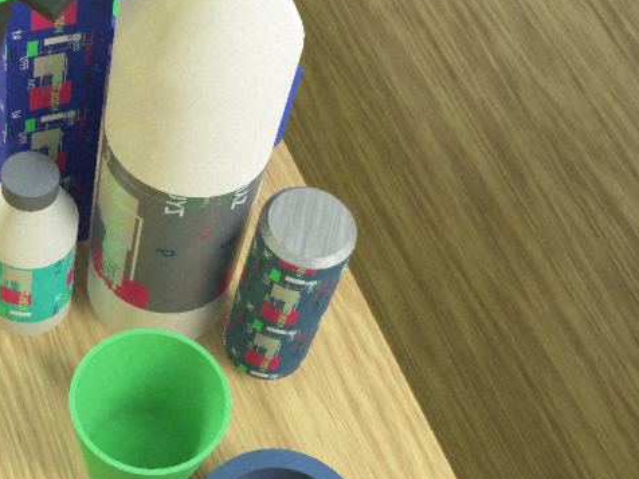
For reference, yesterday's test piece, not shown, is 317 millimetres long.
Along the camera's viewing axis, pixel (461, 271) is 1226 millimetres out.
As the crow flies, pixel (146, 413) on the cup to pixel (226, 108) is 226 millimetres.
